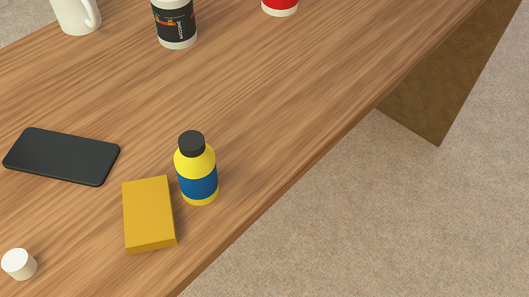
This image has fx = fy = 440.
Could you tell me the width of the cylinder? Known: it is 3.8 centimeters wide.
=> 3.8 centimeters
